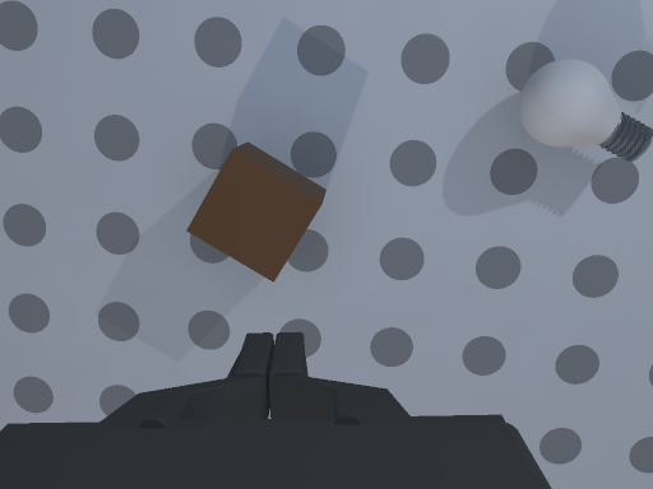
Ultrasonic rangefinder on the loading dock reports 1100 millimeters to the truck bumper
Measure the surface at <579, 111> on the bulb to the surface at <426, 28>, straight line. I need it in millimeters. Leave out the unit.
77
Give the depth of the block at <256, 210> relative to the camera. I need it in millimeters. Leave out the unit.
252
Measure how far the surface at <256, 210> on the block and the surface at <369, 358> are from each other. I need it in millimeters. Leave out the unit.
106
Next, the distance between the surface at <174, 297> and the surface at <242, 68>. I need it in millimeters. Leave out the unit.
120
